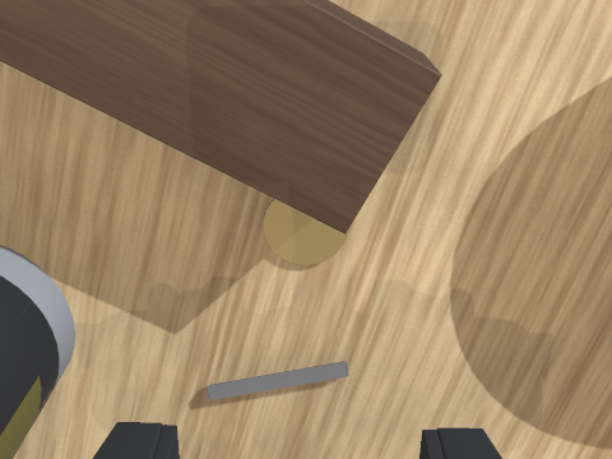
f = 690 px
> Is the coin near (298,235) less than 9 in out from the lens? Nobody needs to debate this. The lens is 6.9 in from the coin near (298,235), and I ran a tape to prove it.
yep
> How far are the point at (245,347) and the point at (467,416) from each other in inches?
2.6
